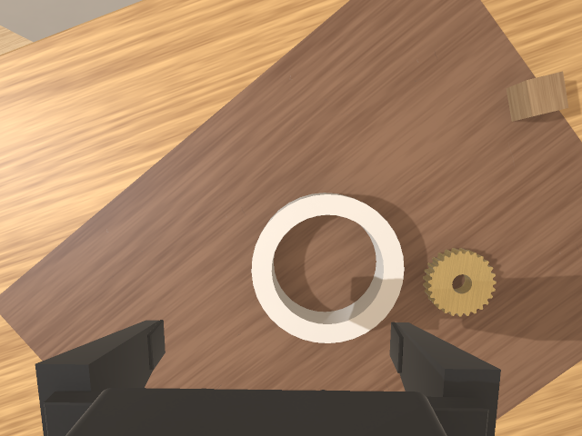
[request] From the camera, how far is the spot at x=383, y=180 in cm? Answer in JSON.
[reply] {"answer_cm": 27.3}
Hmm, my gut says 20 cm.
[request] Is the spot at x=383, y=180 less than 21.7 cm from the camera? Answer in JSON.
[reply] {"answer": false}
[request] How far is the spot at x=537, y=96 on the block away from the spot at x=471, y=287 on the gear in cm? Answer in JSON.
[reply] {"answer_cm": 13.3}
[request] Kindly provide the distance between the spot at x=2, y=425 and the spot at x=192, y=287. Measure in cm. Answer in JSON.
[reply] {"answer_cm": 19.1}
